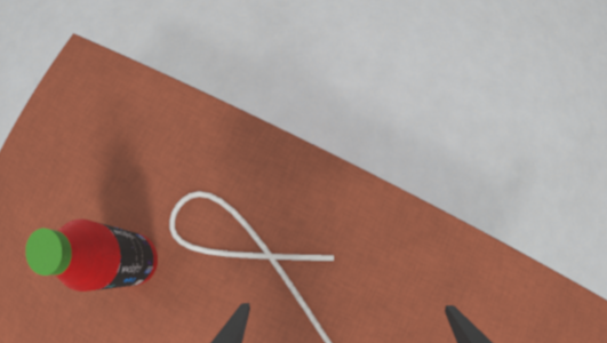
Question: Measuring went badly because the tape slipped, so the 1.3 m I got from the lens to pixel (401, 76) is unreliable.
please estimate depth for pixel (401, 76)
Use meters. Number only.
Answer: 1.461

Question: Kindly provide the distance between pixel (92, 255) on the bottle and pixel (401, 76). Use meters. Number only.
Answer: 1.405

